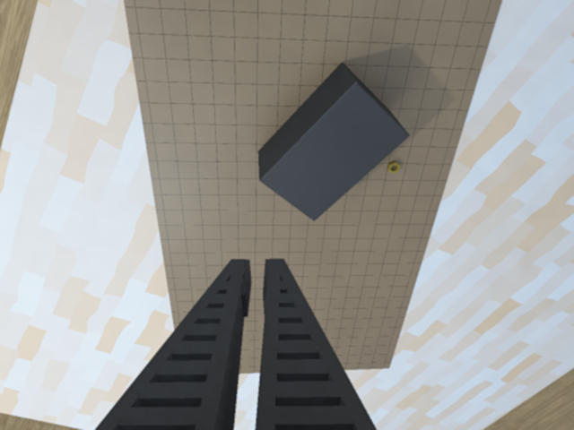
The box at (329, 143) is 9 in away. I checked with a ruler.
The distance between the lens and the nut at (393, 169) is 11.3 in.
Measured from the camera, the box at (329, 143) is 9 in away.
